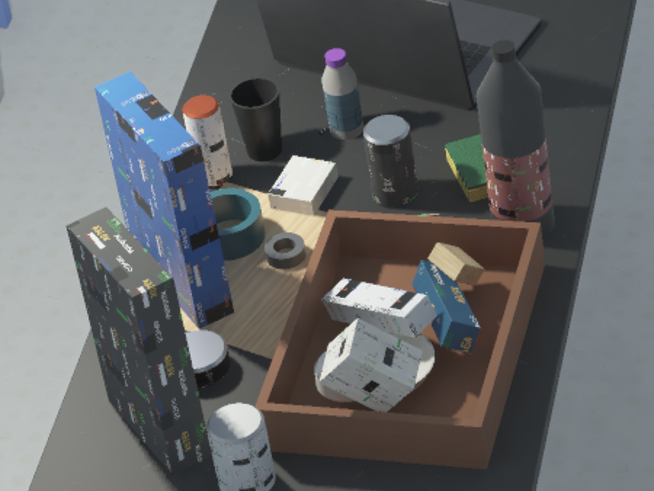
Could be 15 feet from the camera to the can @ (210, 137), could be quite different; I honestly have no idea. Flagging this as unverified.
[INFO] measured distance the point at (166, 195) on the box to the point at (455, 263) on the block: 1.3 feet.
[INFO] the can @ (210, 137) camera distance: 13.7 feet.
